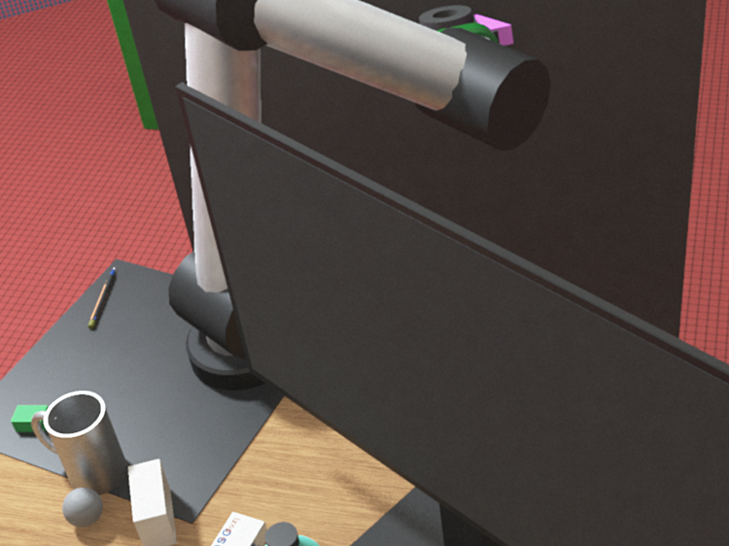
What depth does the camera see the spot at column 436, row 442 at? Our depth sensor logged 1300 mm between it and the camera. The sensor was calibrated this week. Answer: No need to estimate: it's 1300 mm.
